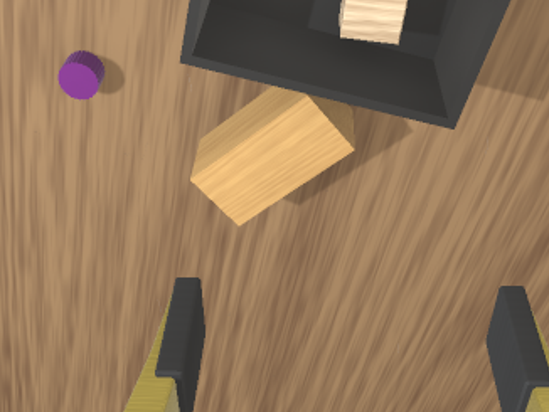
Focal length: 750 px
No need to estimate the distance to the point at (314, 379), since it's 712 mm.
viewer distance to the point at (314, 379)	712 mm
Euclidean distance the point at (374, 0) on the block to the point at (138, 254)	297 mm
